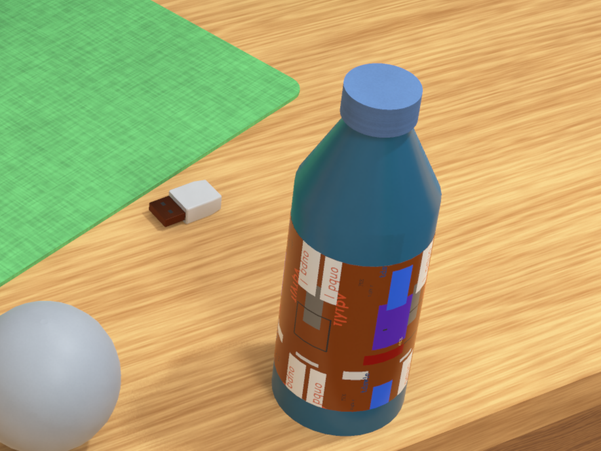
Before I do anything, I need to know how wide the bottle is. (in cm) 5.7 cm wide.
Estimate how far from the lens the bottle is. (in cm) Approximately 65.5 cm.
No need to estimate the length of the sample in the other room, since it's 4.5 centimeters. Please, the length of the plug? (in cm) Maybe 3.4 cm.
